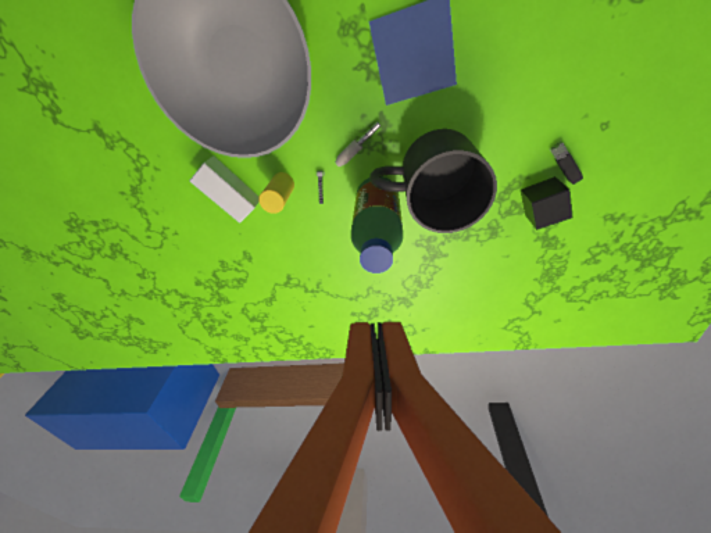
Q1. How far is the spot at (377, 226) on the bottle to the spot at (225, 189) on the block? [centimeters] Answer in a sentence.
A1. A straight line from the spot at (377, 226) on the bottle to the spot at (225, 189) on the block would be 19.5 cm long.

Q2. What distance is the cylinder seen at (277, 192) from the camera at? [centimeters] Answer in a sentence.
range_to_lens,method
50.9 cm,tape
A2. The camera sees the cylinder seen at (277, 192) at a depth of 50.9 cm.

